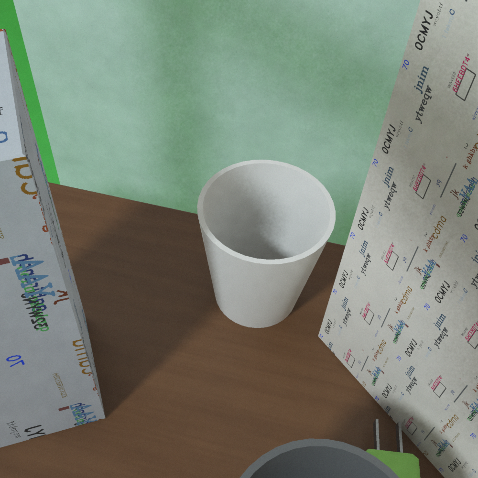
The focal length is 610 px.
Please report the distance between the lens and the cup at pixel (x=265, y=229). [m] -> 0.397 m
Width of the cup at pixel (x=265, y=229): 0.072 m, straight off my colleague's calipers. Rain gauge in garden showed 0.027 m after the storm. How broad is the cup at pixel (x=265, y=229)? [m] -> 0.072 m
